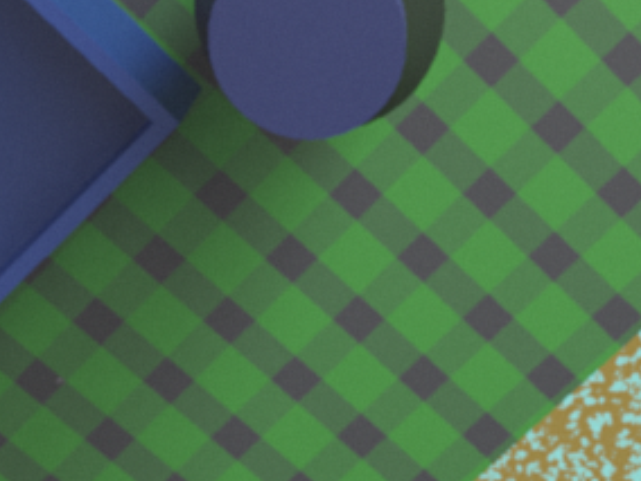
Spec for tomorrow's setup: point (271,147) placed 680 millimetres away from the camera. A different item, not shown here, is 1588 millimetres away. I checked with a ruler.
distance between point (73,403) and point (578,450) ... 126 millimetres
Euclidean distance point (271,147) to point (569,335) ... 85 millimetres
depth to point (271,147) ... 334 millimetres
